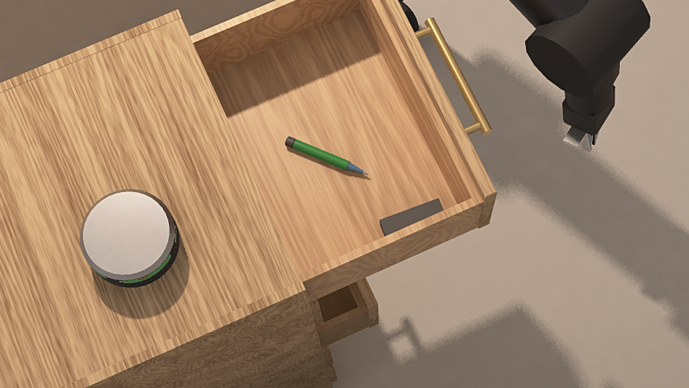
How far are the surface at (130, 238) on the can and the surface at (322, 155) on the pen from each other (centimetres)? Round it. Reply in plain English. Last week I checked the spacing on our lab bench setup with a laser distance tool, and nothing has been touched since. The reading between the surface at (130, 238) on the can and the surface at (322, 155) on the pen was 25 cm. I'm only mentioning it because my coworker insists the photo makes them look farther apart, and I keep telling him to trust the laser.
The stated value is 25 cm.
